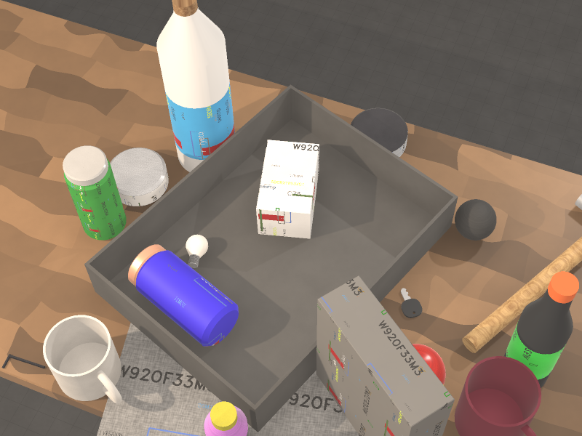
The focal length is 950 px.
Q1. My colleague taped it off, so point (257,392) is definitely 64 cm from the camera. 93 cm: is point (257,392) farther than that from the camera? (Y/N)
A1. N

